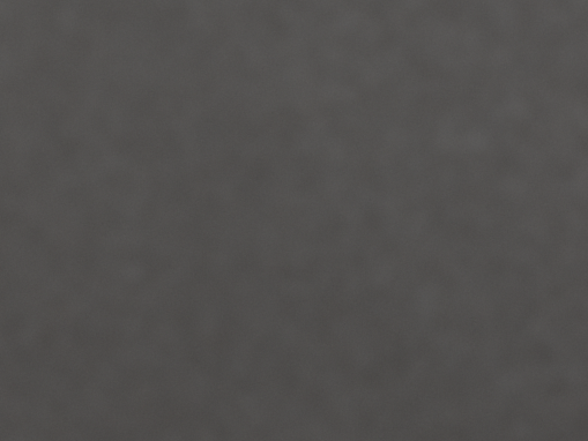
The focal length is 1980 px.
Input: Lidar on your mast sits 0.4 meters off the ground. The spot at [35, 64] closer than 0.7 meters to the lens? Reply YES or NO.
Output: YES
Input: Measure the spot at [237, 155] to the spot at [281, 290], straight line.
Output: Roughly 0.05 meters.
